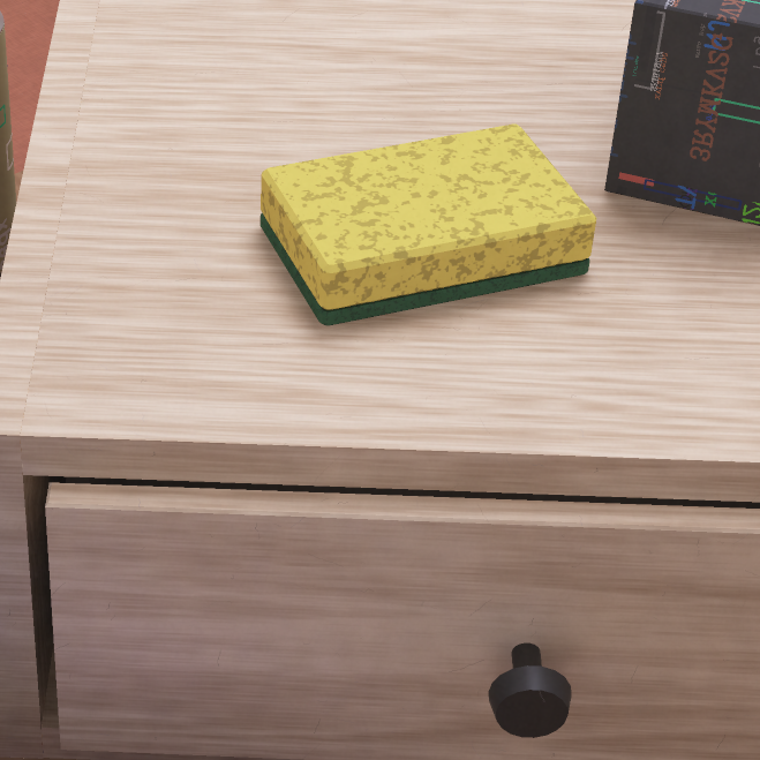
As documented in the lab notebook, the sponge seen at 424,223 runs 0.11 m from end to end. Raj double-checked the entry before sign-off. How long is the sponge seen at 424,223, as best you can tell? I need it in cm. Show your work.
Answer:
Real span = 11.0 cm (from the question)
So the length is 11.0 cm.
